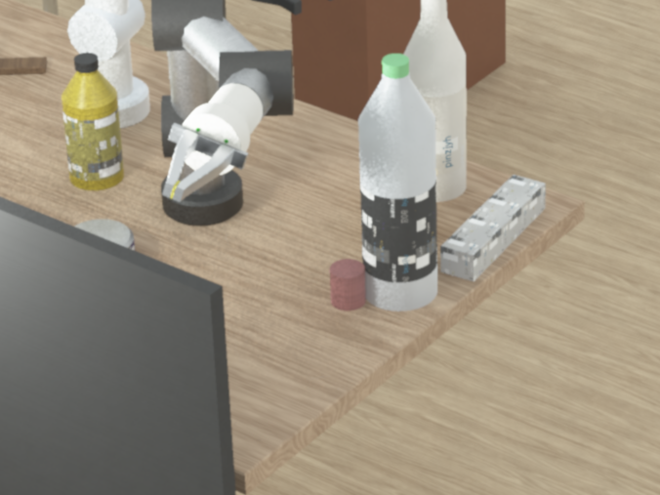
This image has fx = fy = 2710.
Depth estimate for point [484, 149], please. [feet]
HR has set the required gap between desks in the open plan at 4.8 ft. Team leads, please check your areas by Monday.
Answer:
~16 ft
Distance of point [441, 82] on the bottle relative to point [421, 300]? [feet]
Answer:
~1 ft
